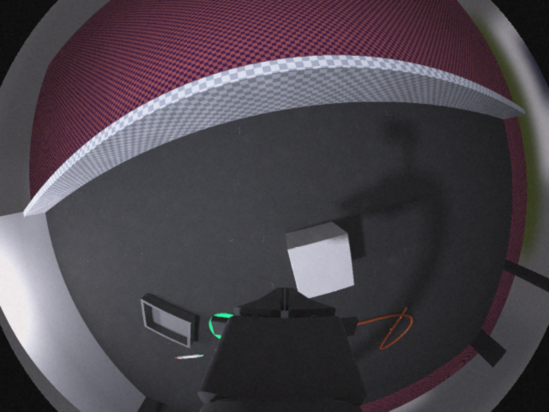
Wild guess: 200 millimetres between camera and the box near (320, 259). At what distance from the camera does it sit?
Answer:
243 millimetres.
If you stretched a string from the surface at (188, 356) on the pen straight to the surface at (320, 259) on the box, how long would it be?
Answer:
494 millimetres.
